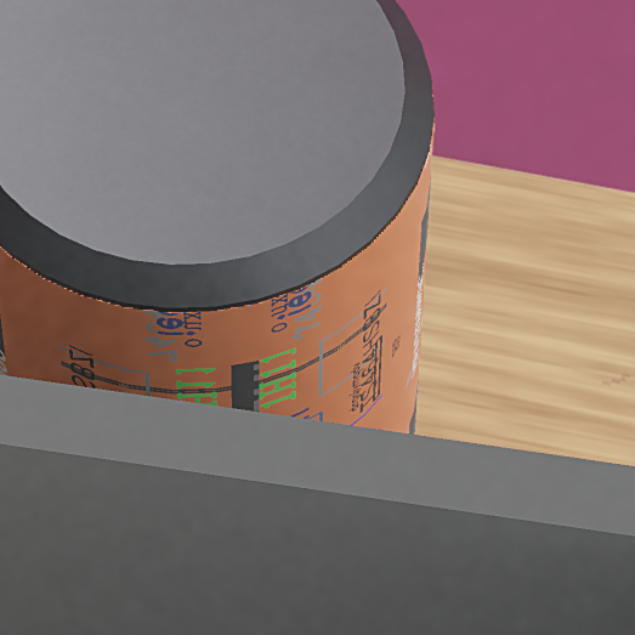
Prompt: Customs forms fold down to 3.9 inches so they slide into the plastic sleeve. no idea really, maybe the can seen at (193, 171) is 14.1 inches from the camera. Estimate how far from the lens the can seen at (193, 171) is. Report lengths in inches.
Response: 18.1

